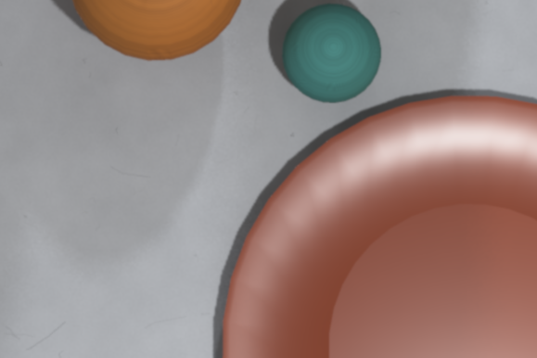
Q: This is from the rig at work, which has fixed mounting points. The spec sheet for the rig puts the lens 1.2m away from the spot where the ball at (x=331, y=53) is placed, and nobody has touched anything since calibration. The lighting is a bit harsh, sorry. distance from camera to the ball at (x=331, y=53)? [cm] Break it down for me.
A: Depth = 120.0 cm (your figure)
No estimate is needed, so the answer is 120.0 cm.
